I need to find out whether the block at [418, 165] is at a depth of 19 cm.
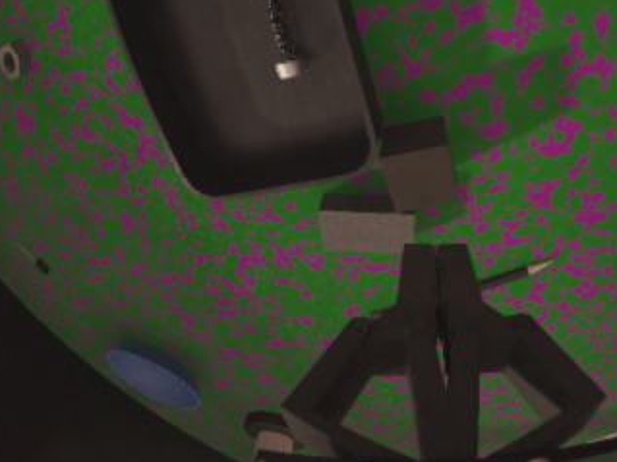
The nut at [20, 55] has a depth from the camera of 23.5 cm.
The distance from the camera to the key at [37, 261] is 41.4 cm.
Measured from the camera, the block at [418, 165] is 19.2 cm away.
